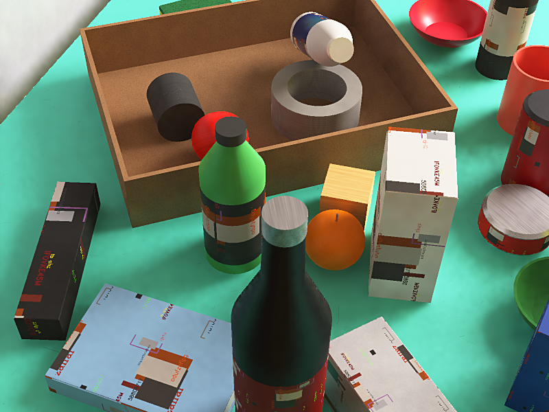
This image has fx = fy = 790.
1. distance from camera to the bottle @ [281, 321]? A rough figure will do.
55 centimetres
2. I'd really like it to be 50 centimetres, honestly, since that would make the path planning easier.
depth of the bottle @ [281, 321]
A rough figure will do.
55 centimetres
